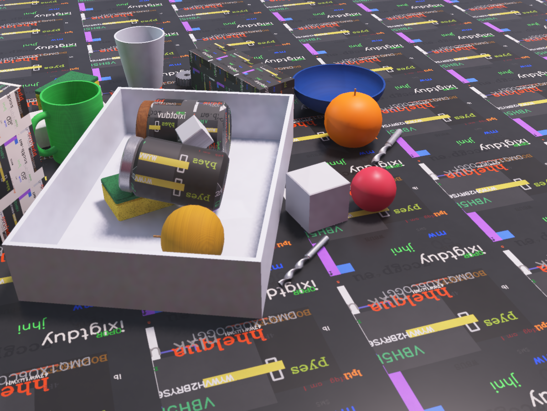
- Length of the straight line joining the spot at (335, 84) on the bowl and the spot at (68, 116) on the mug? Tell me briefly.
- It comes to 46 cm.
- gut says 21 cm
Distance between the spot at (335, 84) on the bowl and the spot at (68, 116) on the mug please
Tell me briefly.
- ~46 cm
